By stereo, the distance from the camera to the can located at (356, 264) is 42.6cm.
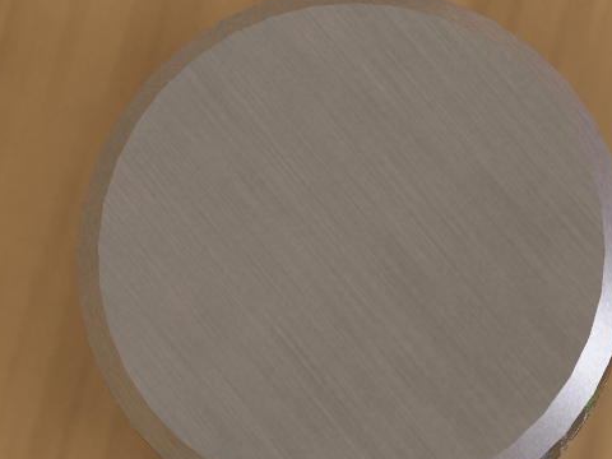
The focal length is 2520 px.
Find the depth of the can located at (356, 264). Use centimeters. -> 42.6
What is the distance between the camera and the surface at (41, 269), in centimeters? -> 47.1
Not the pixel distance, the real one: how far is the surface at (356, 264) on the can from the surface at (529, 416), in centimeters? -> 3.9
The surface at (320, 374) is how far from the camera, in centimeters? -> 42.3
